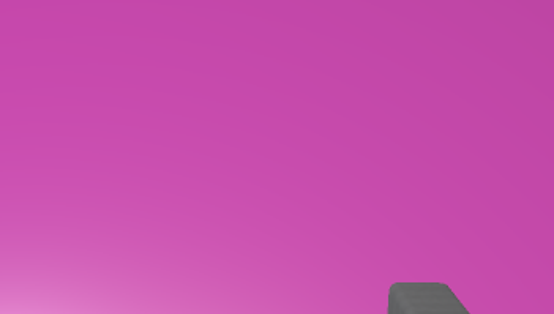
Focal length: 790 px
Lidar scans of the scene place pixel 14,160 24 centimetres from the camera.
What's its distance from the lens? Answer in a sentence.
Relative to the camera, pixel 14,160 sits at a depth of 24 centimetres.
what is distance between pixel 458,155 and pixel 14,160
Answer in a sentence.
Taking depth into account, pixel 458,155 and pixel 14,160 are 13.4 centimetres apart.
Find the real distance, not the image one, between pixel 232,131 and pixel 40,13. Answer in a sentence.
From pixel 232,131 to pixel 40,13 it is 7.9 centimetres.
